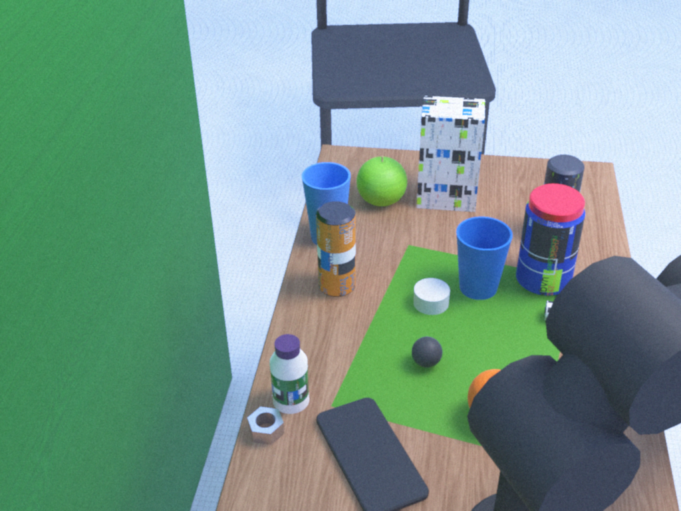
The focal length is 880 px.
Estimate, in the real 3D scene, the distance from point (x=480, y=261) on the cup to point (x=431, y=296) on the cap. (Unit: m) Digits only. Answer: 0.083
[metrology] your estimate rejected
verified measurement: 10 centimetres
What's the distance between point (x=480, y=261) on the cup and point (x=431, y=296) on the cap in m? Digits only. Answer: 0.1
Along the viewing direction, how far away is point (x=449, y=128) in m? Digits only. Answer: 1.588
